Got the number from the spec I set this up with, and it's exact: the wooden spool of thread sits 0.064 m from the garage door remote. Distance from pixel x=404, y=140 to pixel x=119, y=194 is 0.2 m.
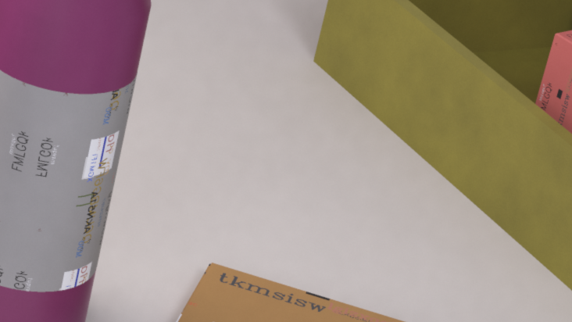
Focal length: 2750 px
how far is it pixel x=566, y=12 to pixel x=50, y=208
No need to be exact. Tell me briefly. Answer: 0.6 m
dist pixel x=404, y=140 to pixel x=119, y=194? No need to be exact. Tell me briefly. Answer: 0.2 m
